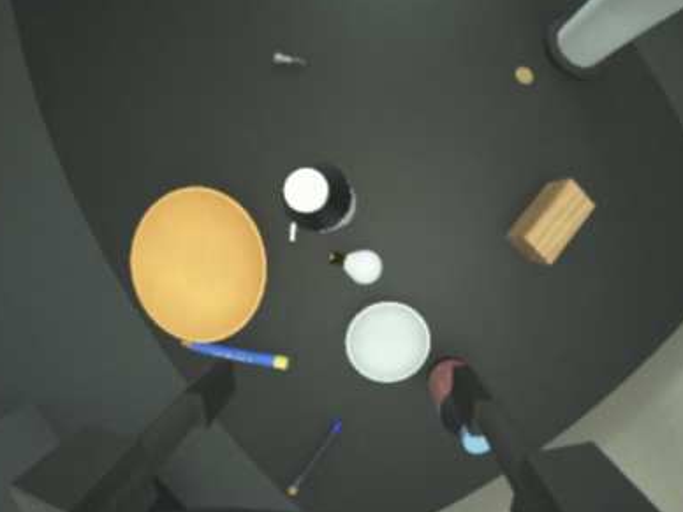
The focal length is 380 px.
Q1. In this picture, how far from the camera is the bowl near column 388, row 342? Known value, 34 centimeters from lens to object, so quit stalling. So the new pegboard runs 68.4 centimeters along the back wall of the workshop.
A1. 34 centimeters

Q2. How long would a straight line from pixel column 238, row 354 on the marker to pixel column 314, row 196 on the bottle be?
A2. 20.5 centimeters

